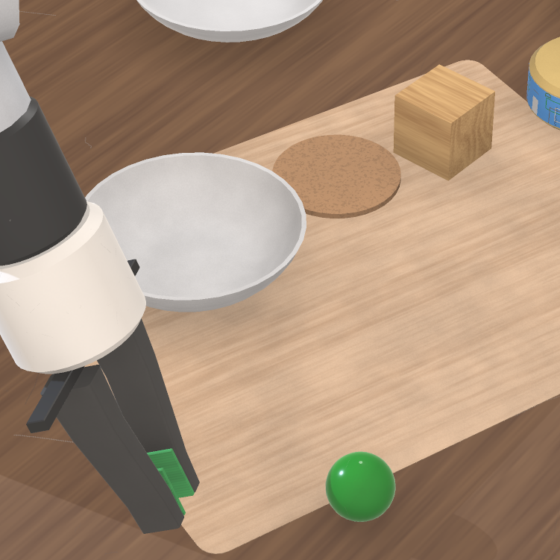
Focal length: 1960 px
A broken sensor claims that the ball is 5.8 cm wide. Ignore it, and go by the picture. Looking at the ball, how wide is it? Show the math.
Depth: about 109.9 cm
Edges: (326, 486), (394, 486)
Size in the image = 394 - 326 = 68 px
Actual size = depth * size in the image / focal length = 109.9 * 68 / 1960 = 3.8 cm
